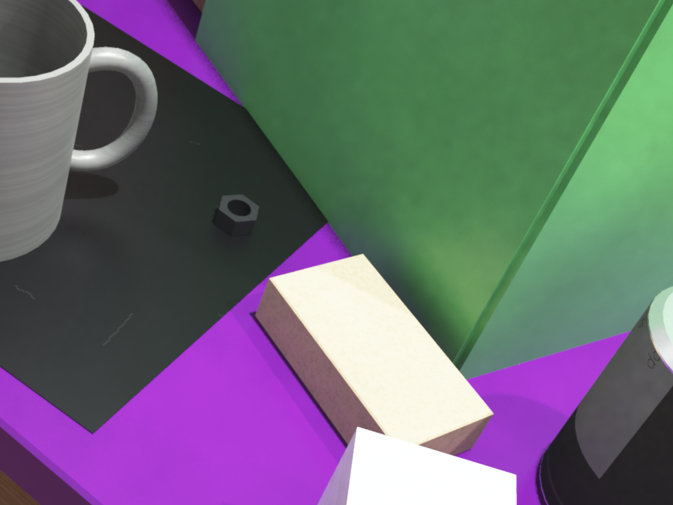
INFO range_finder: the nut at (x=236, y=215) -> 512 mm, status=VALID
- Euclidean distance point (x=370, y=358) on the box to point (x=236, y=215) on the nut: 105 mm
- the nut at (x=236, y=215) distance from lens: 512 mm
